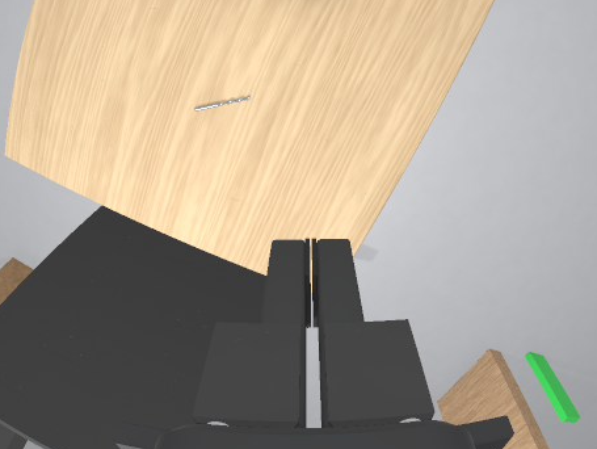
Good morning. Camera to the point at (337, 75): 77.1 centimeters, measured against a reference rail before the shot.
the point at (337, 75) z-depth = 77.1 centimeters.
